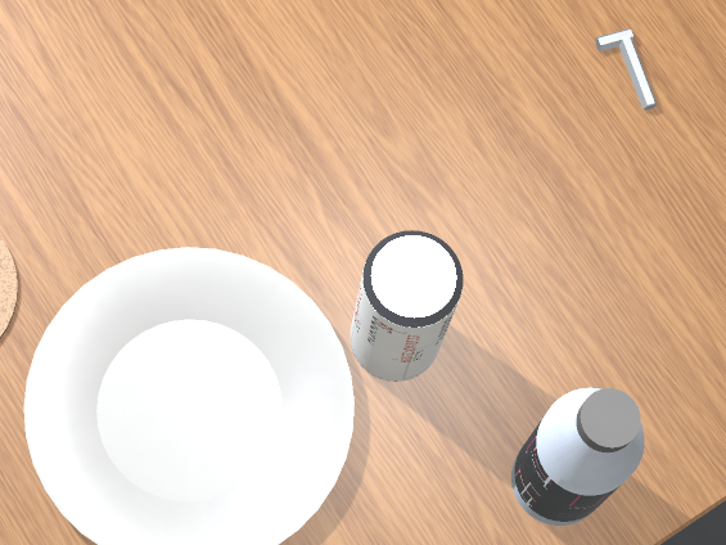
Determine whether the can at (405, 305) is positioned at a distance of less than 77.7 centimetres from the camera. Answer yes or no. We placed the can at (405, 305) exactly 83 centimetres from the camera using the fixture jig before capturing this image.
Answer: No
